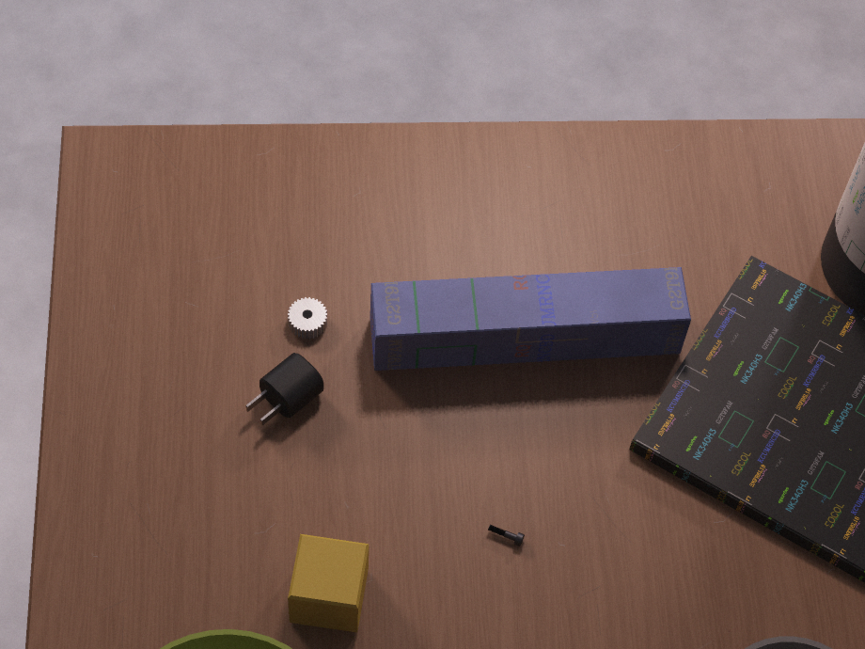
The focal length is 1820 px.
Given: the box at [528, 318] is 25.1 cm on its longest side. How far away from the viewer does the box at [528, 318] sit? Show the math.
Actual size: about 25.1 cm (given)
Endpoints: (370, 327), (689, 309)
Size in pixels = sqrt((689 - 370)^2 + (327 - 309)^2) = 320 px
Depth = focal length * actual size / size in pixels = 1820 * 25.1 / 320 = 142.8 cm
